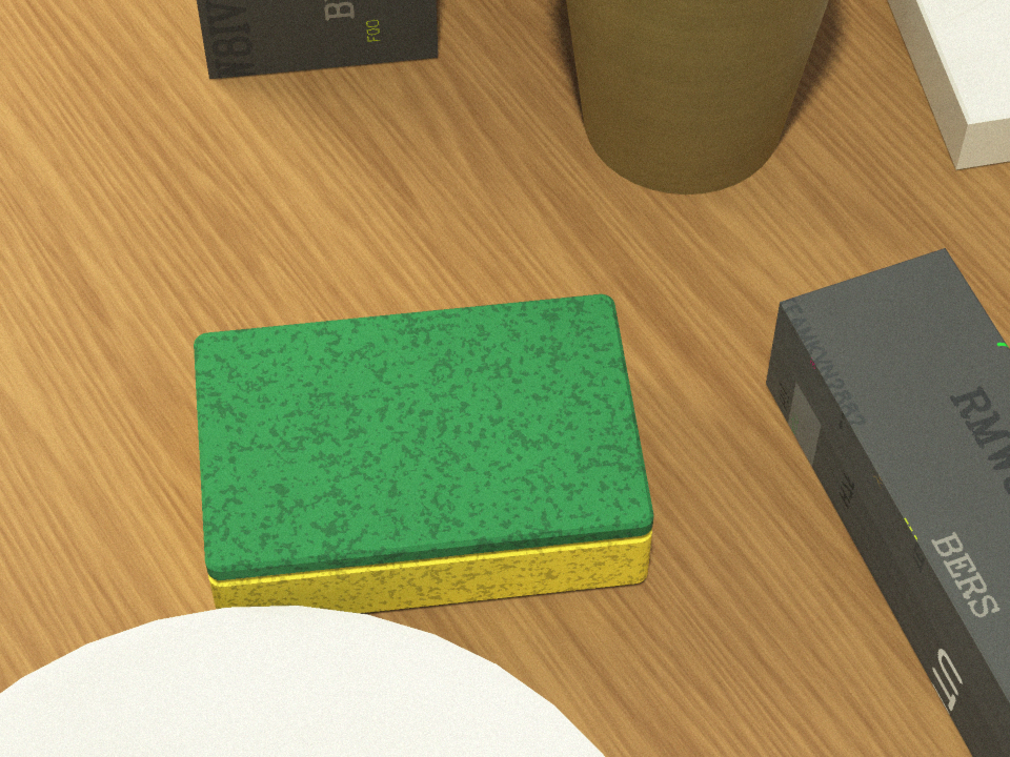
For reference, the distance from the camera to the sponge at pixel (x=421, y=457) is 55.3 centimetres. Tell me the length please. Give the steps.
Depth ≈ 55.3 cm (as stated)
Endpoints: (201, 480), (639, 437)
Apparent size = sqrt((639 - 201)^2 + (480 - 437)^2) = 440 px
Focal length ≈ 2230 px
Physical size = depth * apparent size / focal length = 55.3 * 440 / 2230 = 10.9 cm
